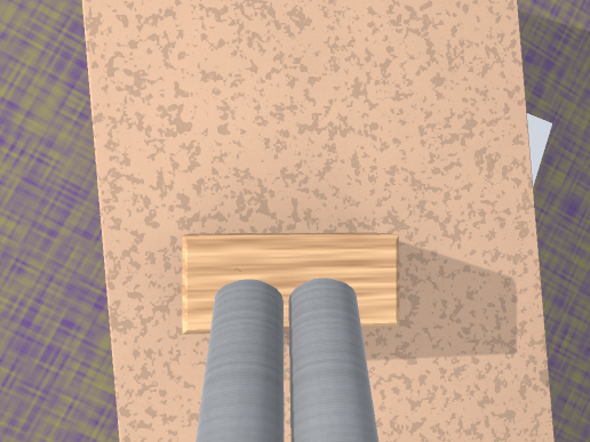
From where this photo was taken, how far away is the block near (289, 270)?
approx. 12 centimeters
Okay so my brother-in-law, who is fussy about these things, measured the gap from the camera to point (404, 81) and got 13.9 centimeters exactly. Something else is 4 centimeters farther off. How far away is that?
17.9 centimeters
